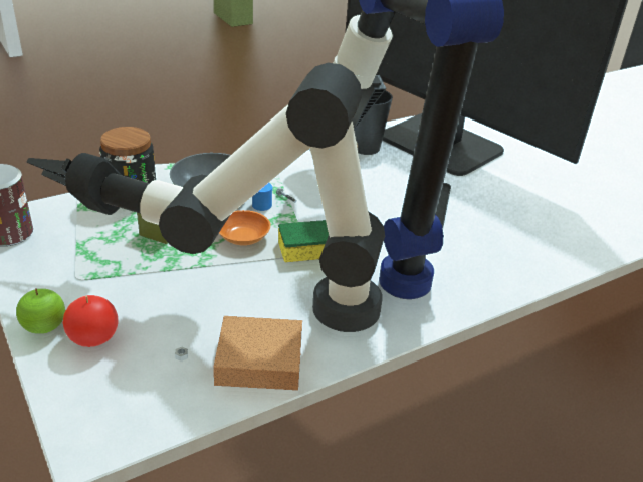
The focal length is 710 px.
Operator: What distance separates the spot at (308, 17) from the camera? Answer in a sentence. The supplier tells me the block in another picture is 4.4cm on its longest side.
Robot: The spot at (308, 17) has a depth from the camera of 456.2cm.
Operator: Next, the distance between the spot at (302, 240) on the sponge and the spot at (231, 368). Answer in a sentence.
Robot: The segment joining the spot at (302, 240) on the sponge and the spot at (231, 368) has a length of 28.4cm.
